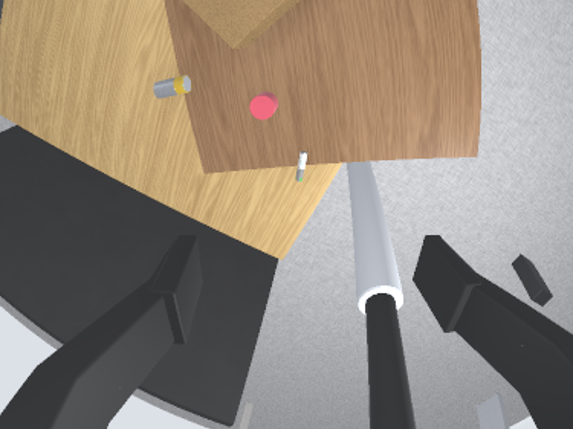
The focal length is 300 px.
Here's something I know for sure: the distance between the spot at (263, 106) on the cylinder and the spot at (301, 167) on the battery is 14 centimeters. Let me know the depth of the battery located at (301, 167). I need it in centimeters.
56.8
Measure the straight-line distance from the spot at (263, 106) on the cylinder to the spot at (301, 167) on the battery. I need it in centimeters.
14
